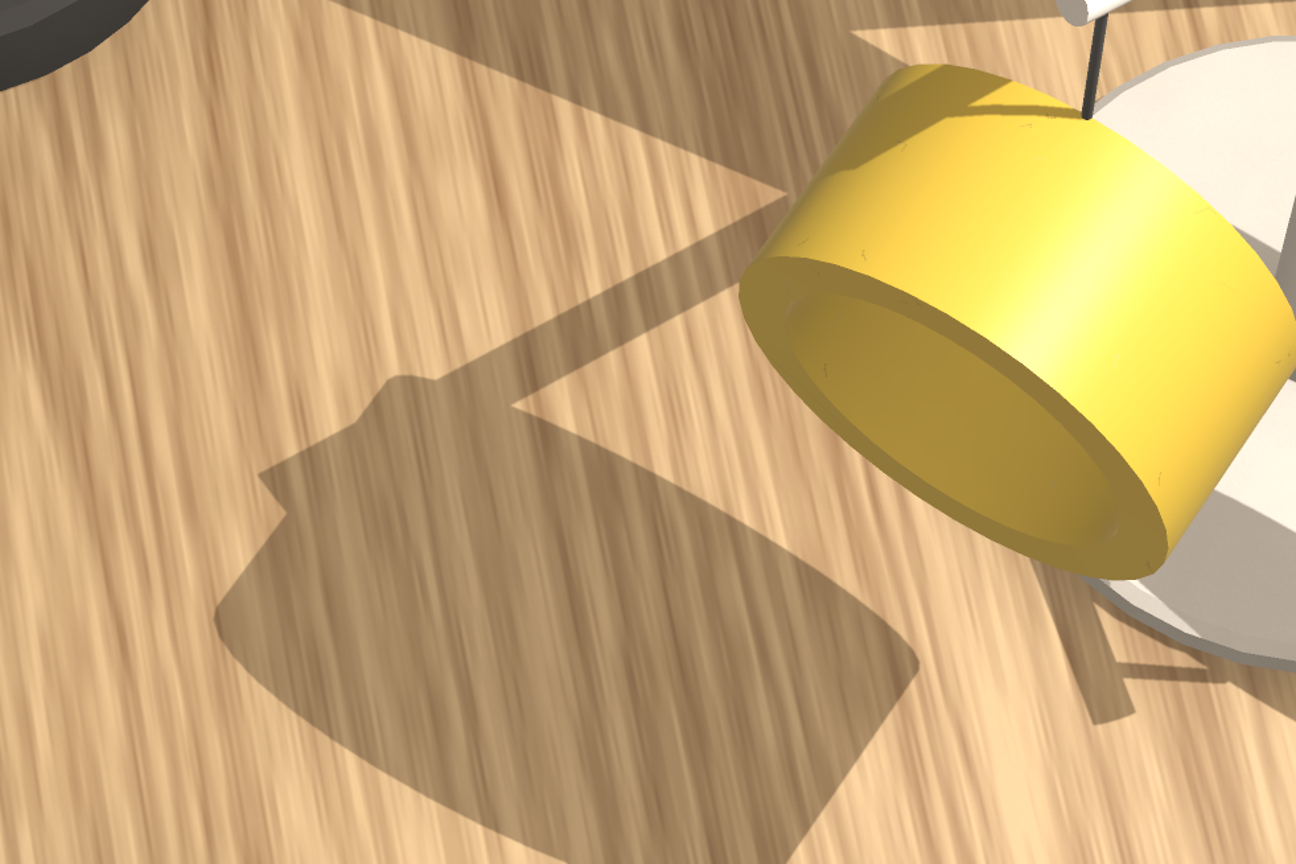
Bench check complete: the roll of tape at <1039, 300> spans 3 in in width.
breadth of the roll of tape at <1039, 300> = 3 in
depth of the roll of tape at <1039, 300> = 28 in
